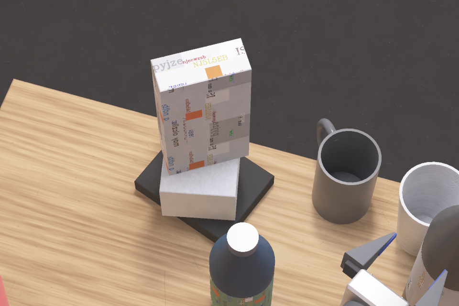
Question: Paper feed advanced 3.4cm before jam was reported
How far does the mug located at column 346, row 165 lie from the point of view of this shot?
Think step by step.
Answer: Real size ≈ 6.7 cm
Opposite edges: (316, 170), (378, 174)
Size in the image = sqrt((378 - 316)^2 + (174 - 170)^2) = 62 px
Focal length ≈ 1130 px
Distance from the camera = focal length * real size / size in the image = 1130 * 6.7 / 62 = 122.1 cm
